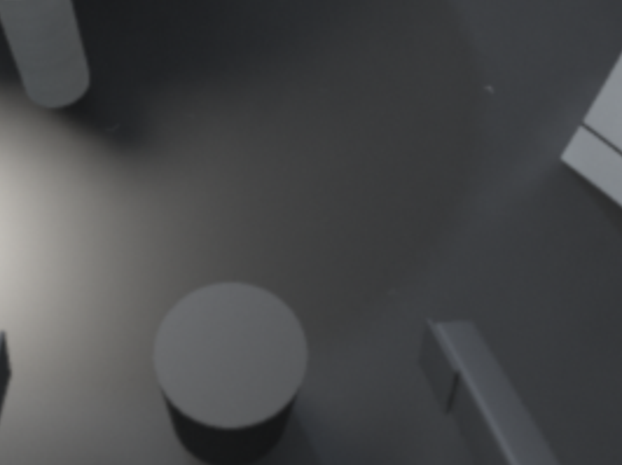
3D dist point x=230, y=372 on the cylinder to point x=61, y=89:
11 cm
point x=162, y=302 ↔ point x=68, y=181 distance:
4.5 cm
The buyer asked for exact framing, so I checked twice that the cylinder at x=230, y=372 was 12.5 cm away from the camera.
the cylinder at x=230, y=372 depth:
12.5 cm
